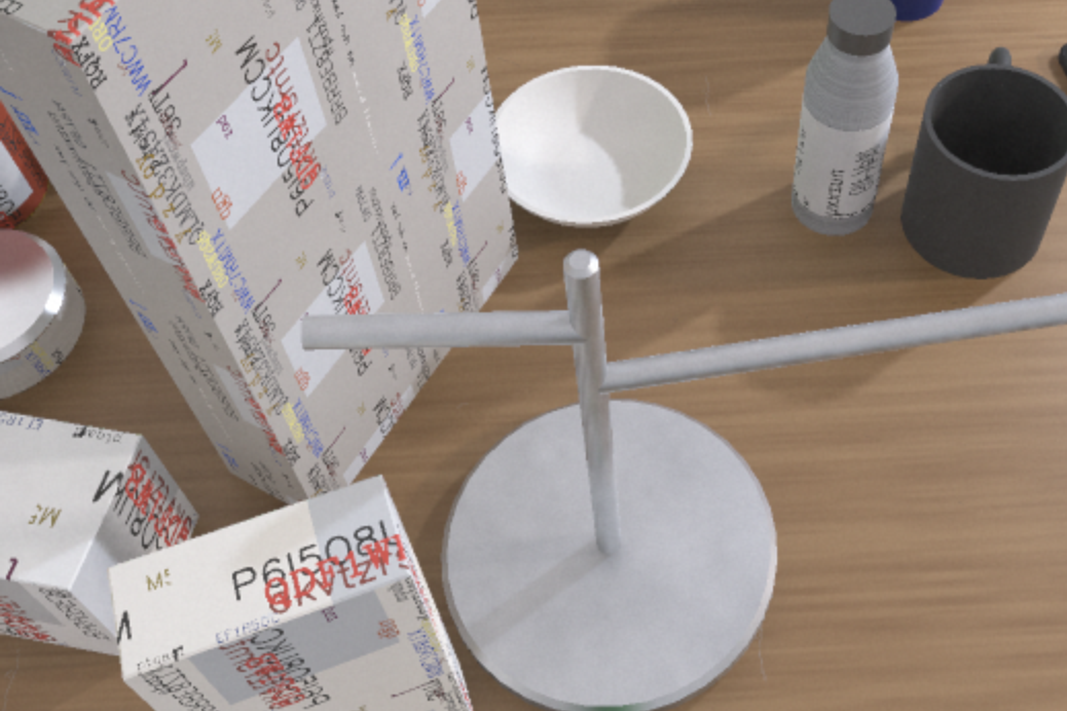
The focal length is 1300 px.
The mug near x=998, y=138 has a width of 0.072 m.
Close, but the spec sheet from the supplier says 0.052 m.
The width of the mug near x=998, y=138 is 0.052 m.
